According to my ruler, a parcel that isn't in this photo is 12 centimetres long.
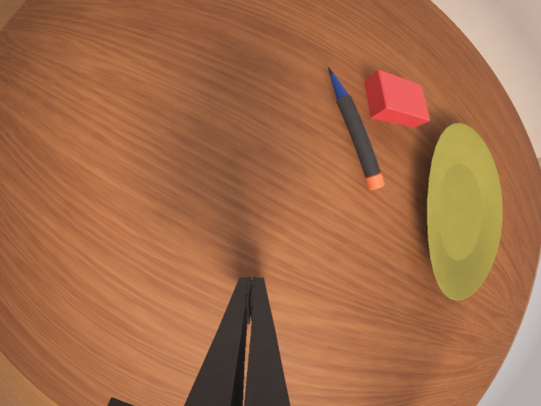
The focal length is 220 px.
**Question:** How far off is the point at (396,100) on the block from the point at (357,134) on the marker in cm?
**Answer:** 5 centimetres

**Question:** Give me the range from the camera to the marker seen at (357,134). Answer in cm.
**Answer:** 15.5 centimetres

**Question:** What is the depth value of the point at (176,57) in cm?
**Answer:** 14.3 centimetres

